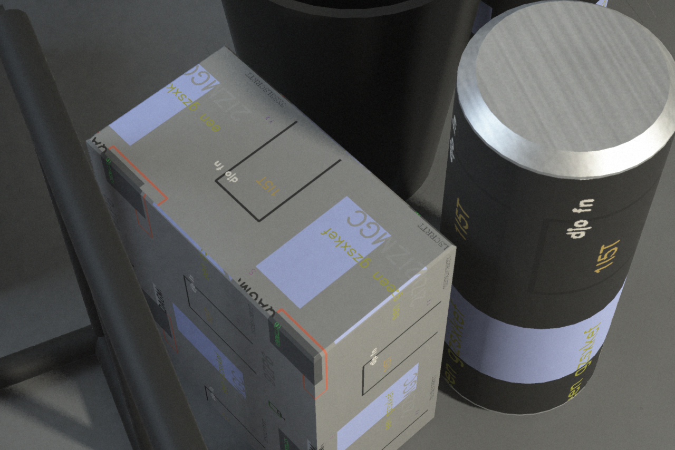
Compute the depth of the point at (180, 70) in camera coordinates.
49.2 cm
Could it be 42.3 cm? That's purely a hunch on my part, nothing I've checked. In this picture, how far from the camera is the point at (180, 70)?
49.2 cm
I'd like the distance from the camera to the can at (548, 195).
31.6 cm
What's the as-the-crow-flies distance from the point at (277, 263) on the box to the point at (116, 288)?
7.4 cm
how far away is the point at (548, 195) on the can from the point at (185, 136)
9.6 cm
